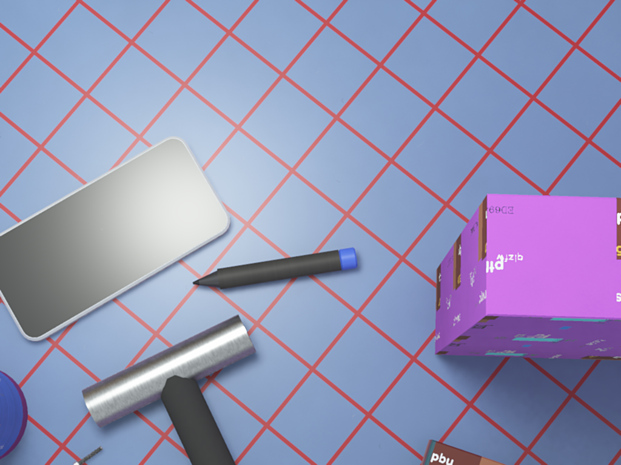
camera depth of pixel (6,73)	908 mm.
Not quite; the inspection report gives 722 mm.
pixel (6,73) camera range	722 mm.
